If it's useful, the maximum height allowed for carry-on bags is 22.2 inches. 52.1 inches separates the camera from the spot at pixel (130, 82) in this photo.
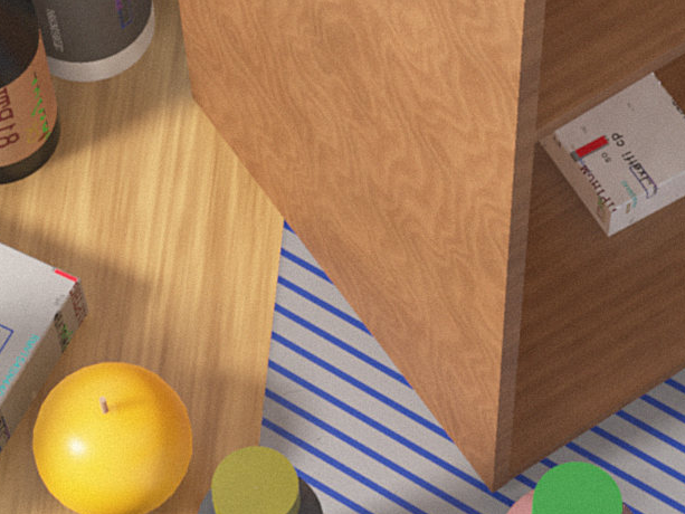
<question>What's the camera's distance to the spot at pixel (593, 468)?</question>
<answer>41.1 inches</answer>
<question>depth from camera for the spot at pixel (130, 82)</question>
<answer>52.1 inches</answer>
